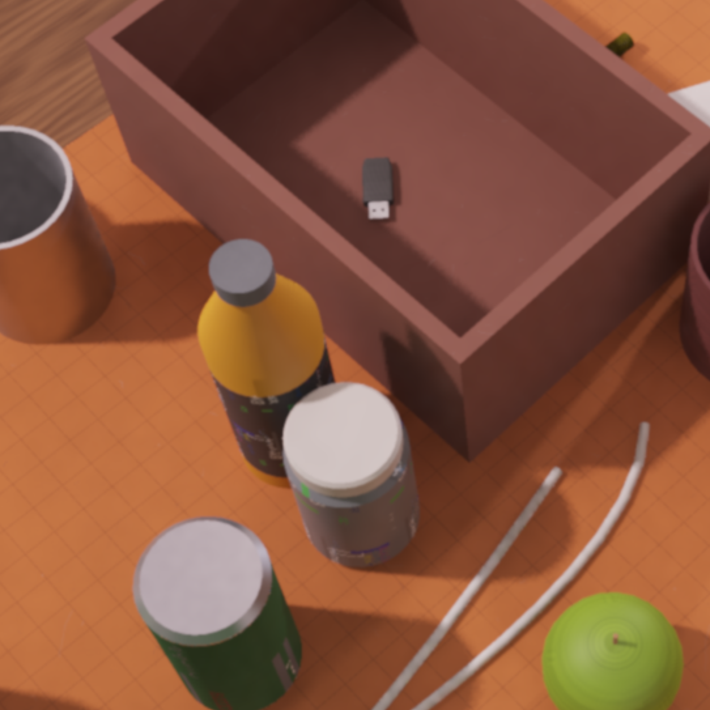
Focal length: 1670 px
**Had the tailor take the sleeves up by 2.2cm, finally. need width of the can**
6.3cm

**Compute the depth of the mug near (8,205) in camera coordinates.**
99.1cm

